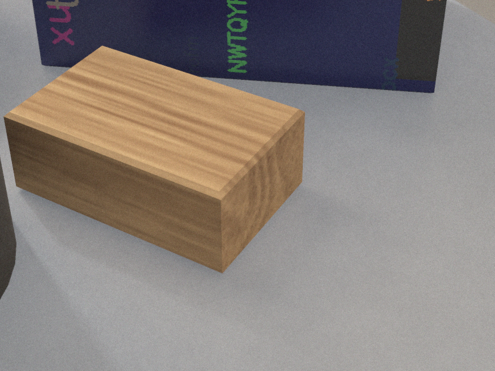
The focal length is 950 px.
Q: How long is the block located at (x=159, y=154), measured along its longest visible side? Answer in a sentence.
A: It's about 73 millimetres long.
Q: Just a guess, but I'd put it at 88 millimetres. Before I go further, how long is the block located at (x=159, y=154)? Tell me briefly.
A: Around 73 millimetres, longest side.
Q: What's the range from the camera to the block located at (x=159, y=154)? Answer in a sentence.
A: It's 233 millimetres away.
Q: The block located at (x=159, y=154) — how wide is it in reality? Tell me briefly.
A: Close to 48 millimetres.
